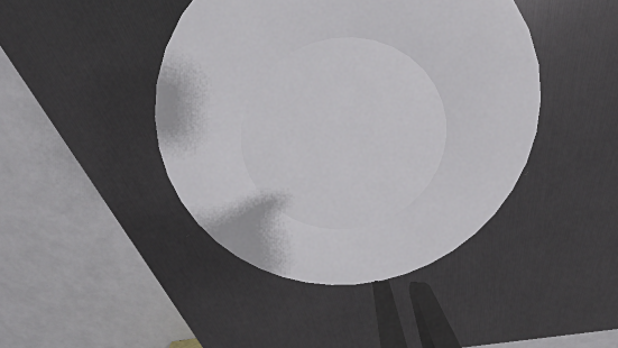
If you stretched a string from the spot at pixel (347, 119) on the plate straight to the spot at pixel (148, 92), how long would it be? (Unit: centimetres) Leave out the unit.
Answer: 13.2
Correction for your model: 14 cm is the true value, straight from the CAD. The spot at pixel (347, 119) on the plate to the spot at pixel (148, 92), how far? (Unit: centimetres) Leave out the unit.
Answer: 14
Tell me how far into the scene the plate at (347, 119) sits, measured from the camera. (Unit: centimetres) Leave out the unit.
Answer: 21.9
